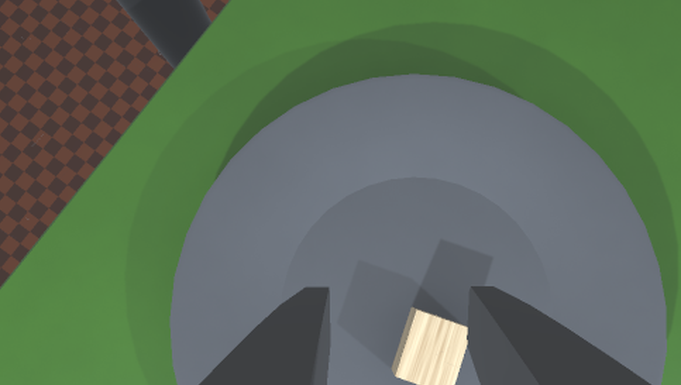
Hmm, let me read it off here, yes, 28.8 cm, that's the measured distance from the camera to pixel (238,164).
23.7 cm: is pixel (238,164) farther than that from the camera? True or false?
true
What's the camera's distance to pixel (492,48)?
roughly 31.7 cm
